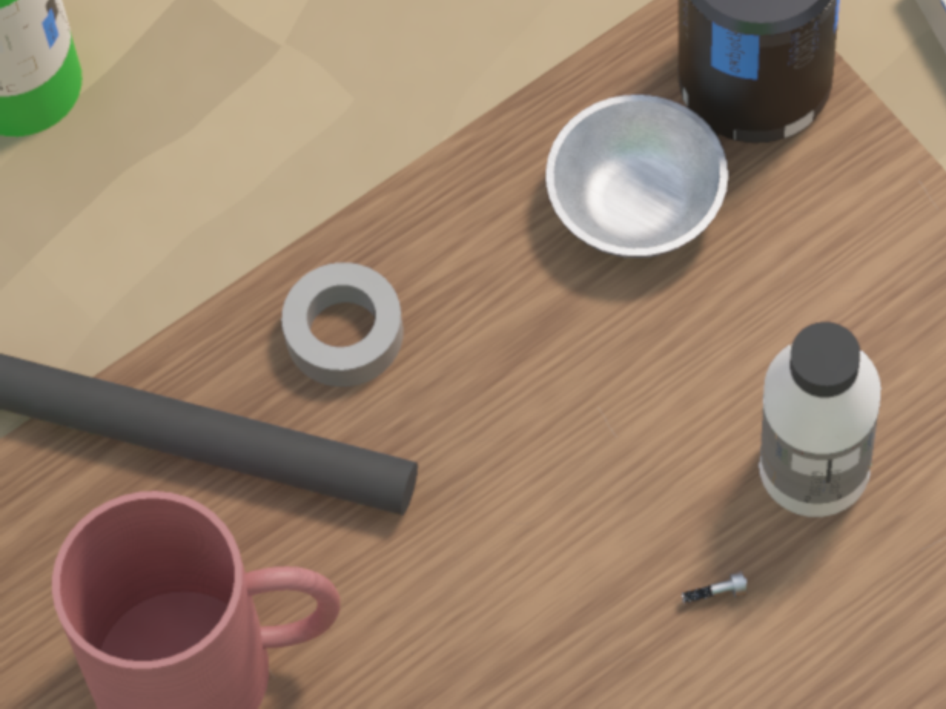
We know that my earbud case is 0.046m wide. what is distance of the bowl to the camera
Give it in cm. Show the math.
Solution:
Actual size ≈ 8.0 cm
Endpoints: (576, 235), (697, 115)
Size in pixels = √((697 − 576)² + (235 − 115)²) = 170 px
Focal length ≈ 3630 px
Distance from the camera = focal length × actual size ÷ size in pixels = 3630 × 8.0 ÷ 170 = 170.8 cm
